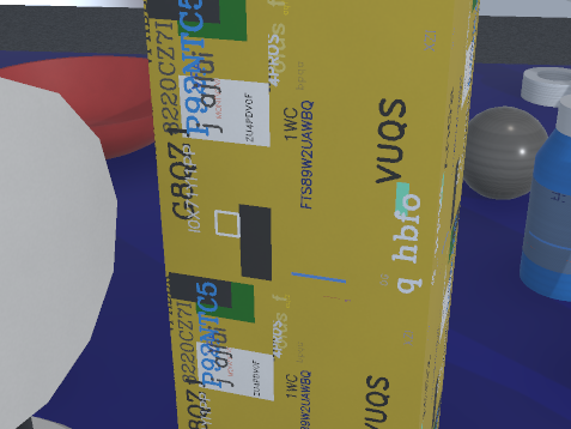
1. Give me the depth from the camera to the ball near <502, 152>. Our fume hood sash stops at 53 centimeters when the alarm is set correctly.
47 centimeters
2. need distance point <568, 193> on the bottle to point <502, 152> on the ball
10 centimeters
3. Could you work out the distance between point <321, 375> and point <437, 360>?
5 centimeters
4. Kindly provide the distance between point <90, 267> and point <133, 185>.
33 centimeters
